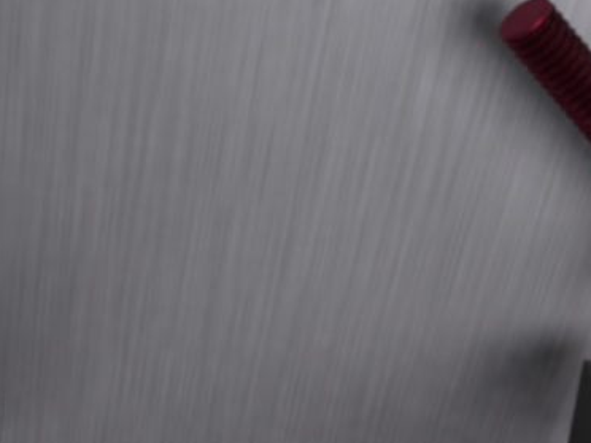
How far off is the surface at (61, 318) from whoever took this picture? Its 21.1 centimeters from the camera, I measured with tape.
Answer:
21.1 centimeters
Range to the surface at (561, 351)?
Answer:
21.8 centimeters
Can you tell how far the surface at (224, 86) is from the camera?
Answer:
19.1 centimeters
